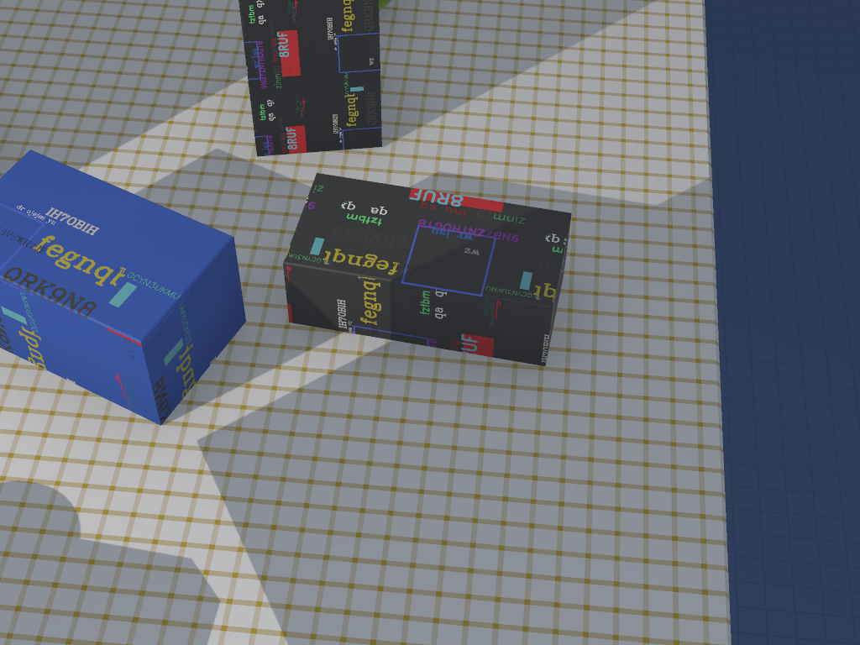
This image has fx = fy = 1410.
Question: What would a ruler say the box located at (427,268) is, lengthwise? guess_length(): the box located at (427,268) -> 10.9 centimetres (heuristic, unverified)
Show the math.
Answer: Depth: about 69.0 cm
Endpoints: (290, 243), (560, 290)
Apparent size = sqrt((560 - 290)^2 + (290 - 243)^2) = 274 px
Physical size = depth * apparent size / focal length = 69.0 * 274 / 1410 = 13.4 cm
